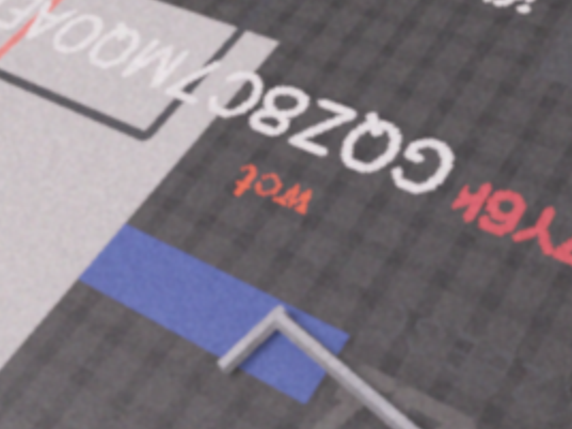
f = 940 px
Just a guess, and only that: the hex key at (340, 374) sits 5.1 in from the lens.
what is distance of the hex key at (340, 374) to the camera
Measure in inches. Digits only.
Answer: 6.4
